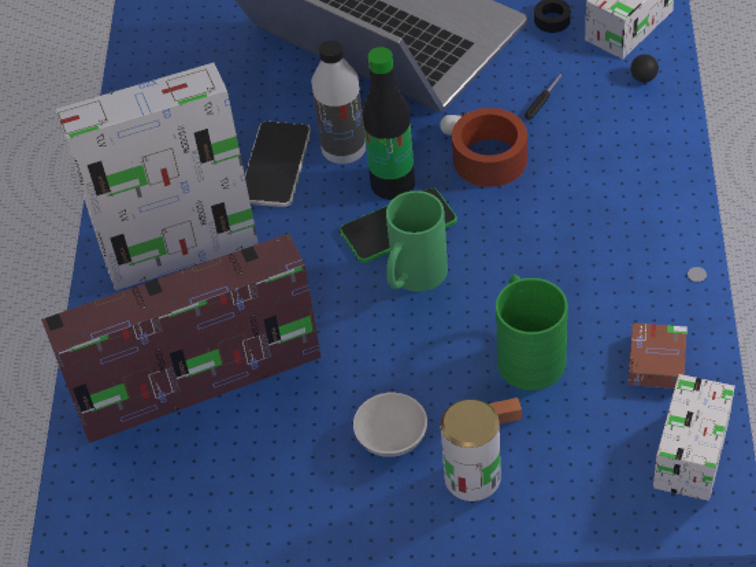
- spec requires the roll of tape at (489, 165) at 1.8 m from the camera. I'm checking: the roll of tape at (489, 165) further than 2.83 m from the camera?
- Nope
